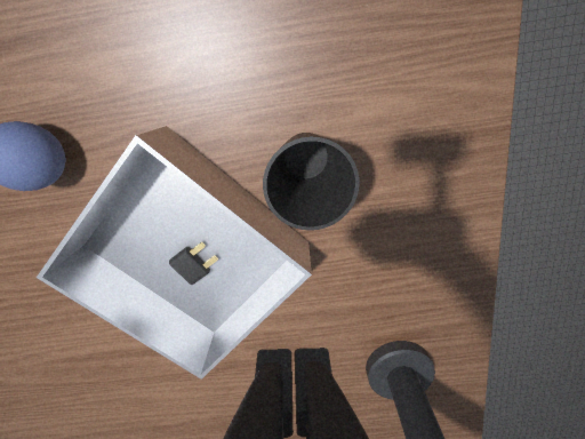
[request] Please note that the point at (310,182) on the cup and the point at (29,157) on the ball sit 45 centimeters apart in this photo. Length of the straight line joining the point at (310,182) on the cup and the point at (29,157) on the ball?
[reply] 45 centimeters
